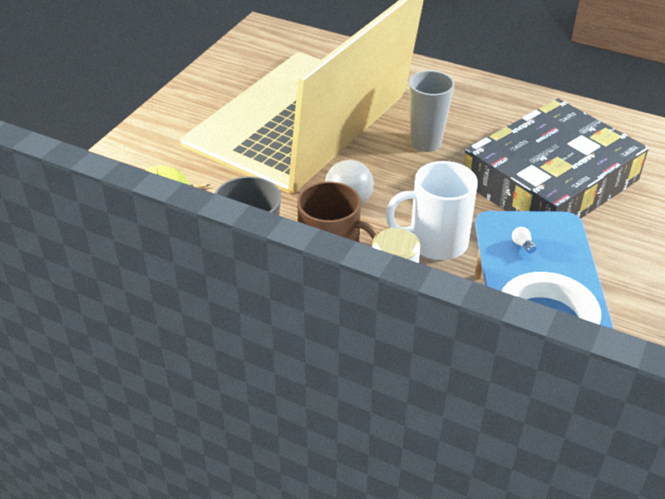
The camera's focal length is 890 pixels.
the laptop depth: 1195 millimeters
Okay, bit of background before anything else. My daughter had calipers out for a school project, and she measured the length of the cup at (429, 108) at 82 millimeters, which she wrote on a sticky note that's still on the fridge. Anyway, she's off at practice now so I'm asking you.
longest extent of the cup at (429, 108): 82 millimeters
